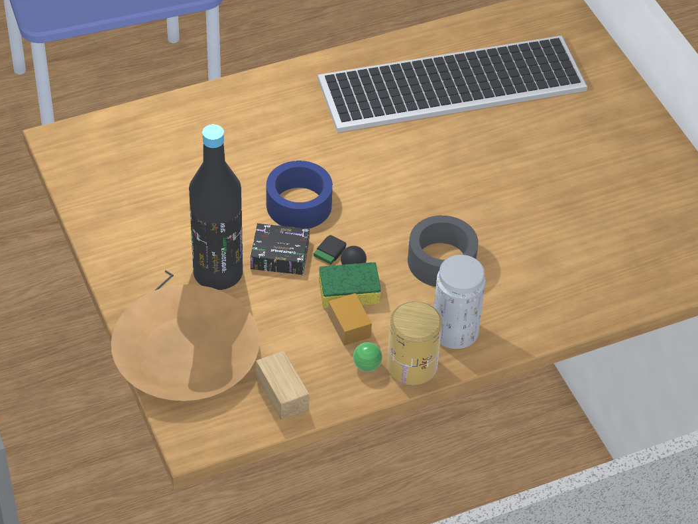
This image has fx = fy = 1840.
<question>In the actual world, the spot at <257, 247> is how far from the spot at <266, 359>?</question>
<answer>0.22 m.</answer>
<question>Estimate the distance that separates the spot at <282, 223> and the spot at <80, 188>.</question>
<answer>0.33 m.</answer>
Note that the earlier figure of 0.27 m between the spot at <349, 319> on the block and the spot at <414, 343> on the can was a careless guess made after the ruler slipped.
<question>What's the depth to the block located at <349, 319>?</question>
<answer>2.72 m.</answer>
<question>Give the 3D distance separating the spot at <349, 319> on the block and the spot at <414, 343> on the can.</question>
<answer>0.15 m.</answer>
